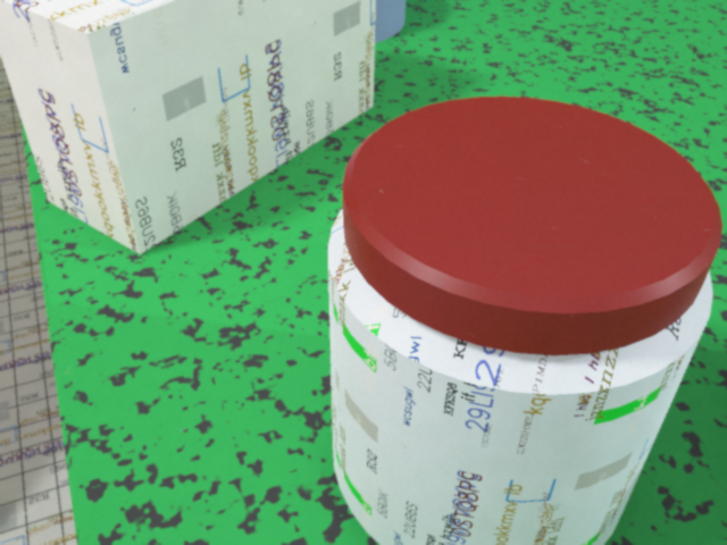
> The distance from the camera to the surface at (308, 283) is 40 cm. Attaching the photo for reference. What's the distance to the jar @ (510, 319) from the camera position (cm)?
18.4
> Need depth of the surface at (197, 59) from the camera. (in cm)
39.1
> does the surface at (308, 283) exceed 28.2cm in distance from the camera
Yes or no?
Yes
